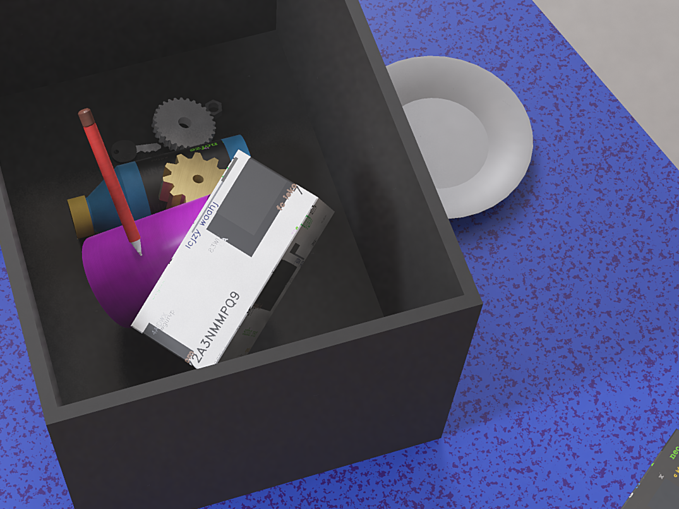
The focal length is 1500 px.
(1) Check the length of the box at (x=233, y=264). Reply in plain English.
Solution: It's 12.8 cm long.
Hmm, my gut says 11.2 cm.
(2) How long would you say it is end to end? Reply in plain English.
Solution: About 12.8 cm, I think.
